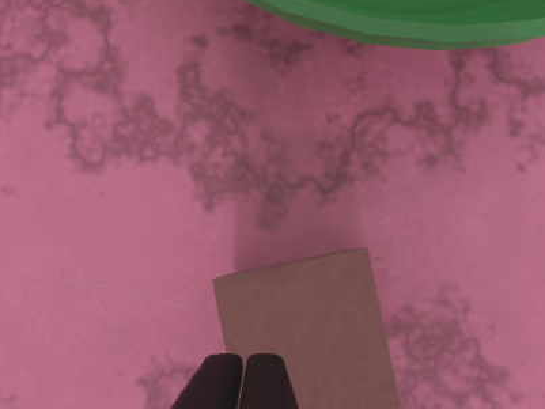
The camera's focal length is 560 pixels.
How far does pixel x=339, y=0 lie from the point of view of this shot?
14.1 cm

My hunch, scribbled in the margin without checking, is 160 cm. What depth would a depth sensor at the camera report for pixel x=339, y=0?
14.1 cm

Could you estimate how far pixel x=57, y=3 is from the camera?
16.8 cm

